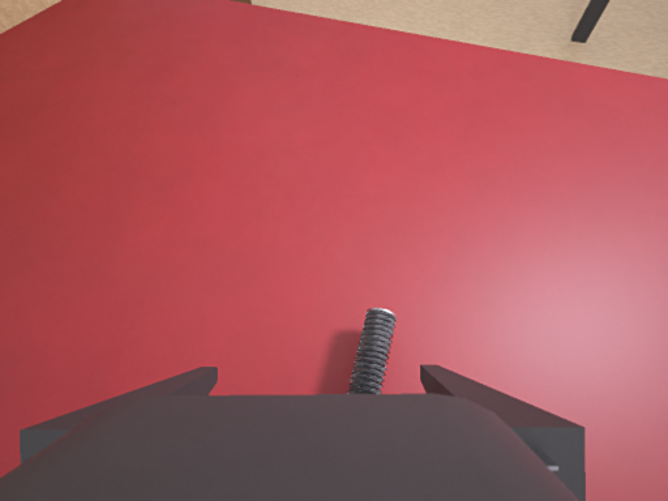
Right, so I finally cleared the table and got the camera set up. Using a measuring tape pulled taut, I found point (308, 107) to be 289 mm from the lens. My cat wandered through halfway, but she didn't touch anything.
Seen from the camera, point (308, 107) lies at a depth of 289 mm.
